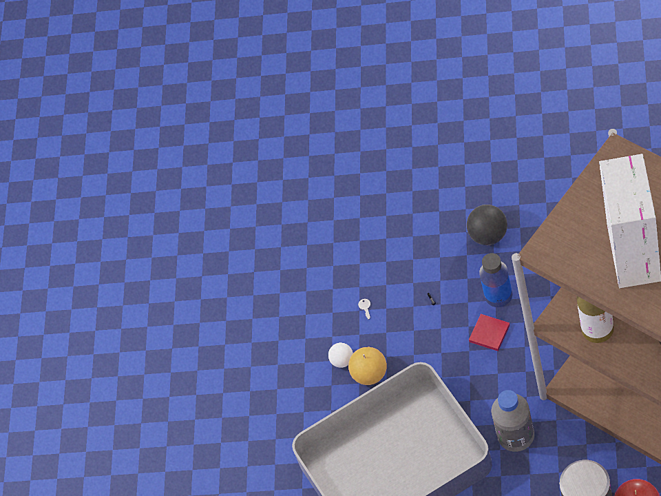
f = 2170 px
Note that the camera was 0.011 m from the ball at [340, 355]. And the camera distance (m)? About 3.46 m, going by the photo. Is 0.011 m a typo?
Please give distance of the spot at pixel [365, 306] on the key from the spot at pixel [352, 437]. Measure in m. 0.23 m.
